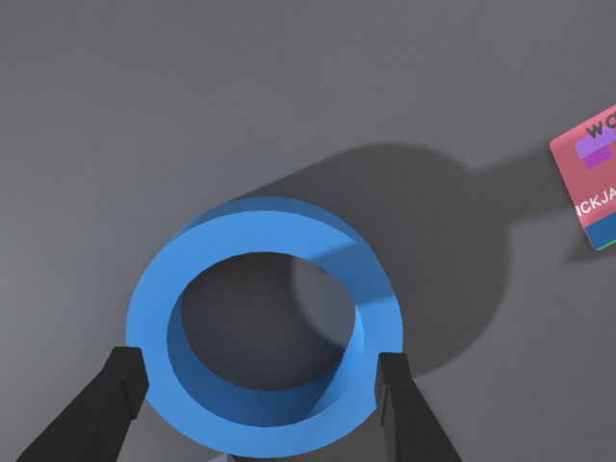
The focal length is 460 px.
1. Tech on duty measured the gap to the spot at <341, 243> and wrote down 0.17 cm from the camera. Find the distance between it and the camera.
Roughly 0.167 m. The 0.17 cm figure must have the wrong number or unit.
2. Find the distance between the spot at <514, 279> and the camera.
0.2 m
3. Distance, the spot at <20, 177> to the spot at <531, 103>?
0.202 m
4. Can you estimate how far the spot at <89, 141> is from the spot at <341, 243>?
0.105 m
